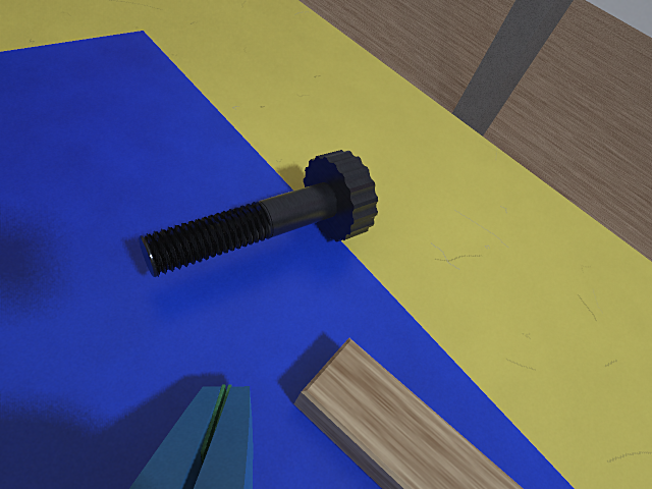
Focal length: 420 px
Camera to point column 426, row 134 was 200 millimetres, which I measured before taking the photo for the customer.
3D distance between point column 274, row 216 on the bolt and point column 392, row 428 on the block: 65 millimetres
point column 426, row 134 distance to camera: 200 millimetres
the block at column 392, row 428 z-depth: 102 millimetres
